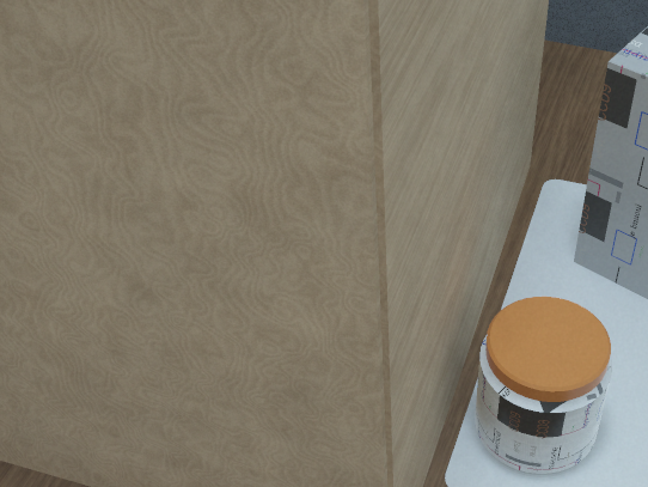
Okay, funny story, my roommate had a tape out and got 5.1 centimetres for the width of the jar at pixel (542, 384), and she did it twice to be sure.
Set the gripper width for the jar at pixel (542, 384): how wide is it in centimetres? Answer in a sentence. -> The jar at pixel (542, 384) has a width of 5.1 cm.
